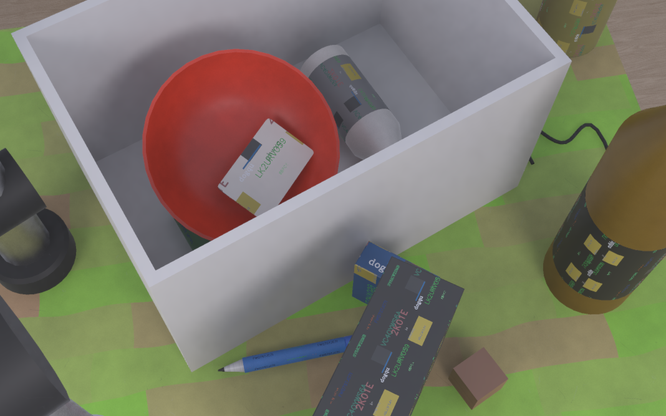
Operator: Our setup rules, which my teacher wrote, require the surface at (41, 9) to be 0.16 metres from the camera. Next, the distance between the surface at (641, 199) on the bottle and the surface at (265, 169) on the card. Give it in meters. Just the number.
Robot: 0.327
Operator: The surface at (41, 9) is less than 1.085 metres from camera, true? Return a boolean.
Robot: false
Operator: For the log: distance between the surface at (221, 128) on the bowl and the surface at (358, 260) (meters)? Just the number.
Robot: 0.179
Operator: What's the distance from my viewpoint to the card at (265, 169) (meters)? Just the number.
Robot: 0.784
